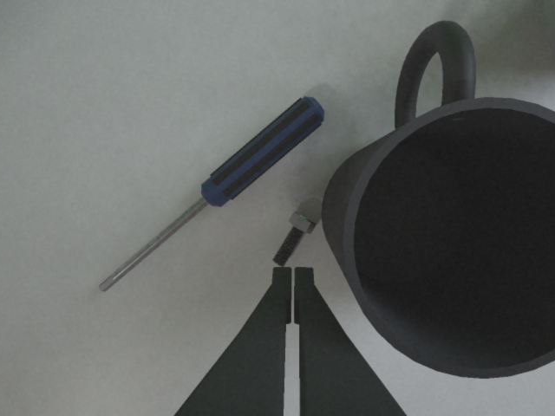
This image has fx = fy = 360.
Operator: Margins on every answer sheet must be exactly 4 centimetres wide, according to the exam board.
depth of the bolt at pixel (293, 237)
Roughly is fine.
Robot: ~19 centimetres
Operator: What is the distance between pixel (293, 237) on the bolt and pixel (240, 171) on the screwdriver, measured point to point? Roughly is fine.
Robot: ~5 centimetres
